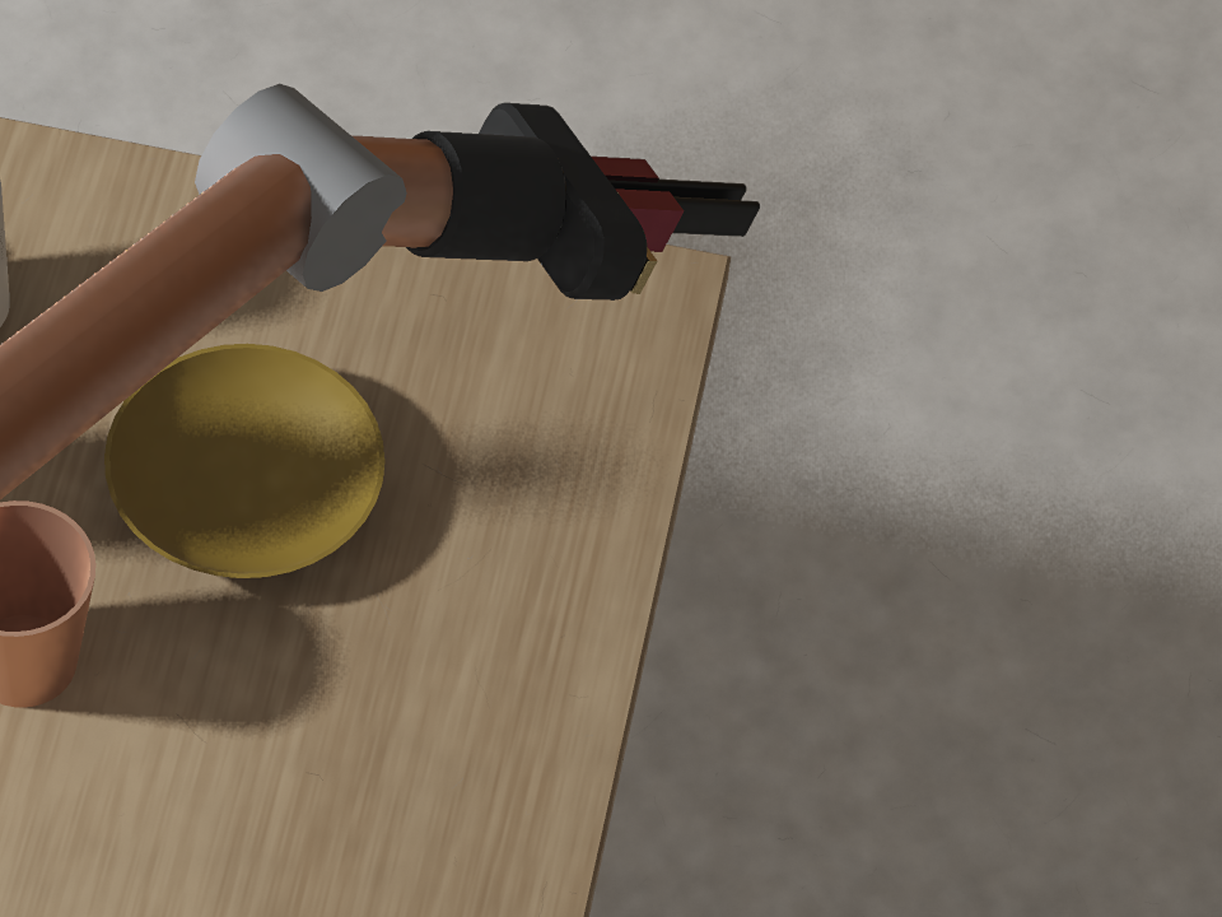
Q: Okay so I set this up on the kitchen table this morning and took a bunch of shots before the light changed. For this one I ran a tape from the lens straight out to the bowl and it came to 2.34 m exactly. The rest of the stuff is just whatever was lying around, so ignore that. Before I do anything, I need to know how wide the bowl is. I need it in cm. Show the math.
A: Depth = 234.0 cm (from the question)
Edge pixels: (105, 461), (383, 461)
Apparent size = 383 - 105 = 278 px
Focal length ≈ 4670 px
Real size = depth × apparent size / focal length = 234.0 × 278 / 4670 = 13.9 cm
